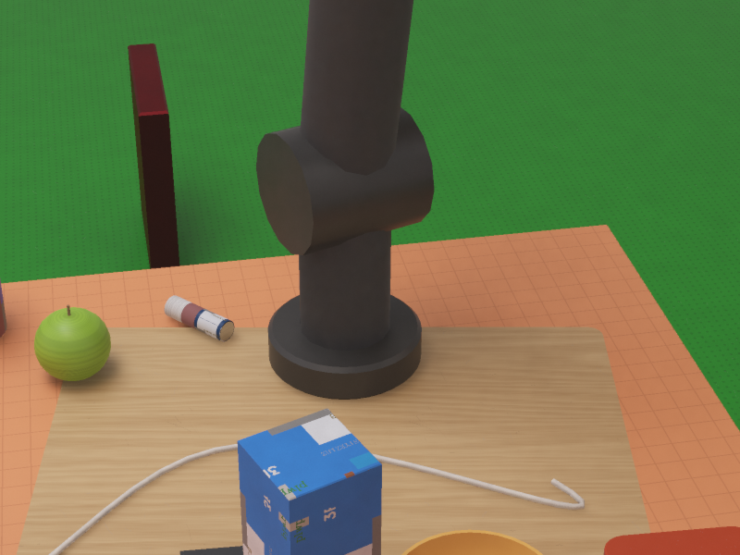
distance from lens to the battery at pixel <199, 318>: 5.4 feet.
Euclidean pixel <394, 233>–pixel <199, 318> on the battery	5.7 feet
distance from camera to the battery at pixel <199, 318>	5.4 feet
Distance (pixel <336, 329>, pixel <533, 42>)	9.3 feet
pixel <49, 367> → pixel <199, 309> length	0.6 feet
